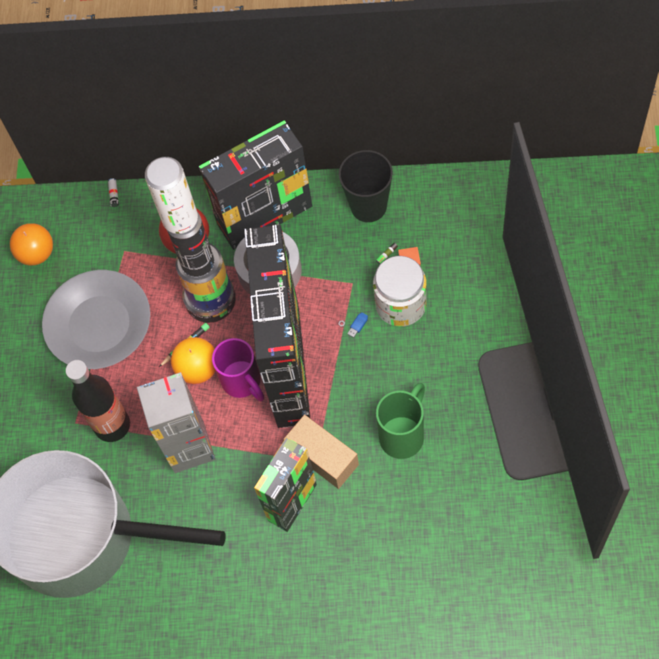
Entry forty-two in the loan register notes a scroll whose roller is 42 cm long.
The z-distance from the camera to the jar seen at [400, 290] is 205 cm.
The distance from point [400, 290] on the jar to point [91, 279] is 53 cm.
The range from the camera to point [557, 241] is 218 cm.
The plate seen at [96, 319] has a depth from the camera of 218 cm.
